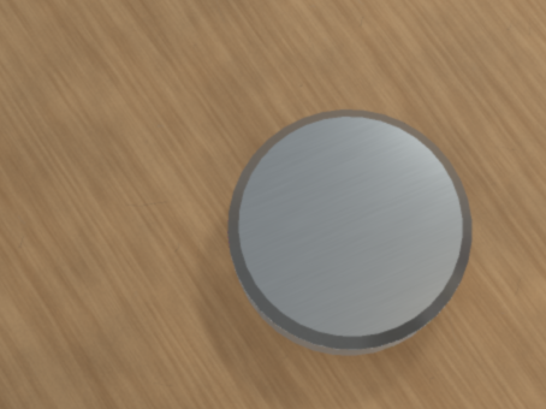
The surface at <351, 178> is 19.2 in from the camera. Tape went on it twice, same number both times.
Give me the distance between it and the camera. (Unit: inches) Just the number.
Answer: 19.2
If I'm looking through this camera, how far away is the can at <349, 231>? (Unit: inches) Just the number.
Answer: 19
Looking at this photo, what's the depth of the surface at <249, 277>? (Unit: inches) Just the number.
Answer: 18.9
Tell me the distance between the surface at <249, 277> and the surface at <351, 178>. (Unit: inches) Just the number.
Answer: 2.7
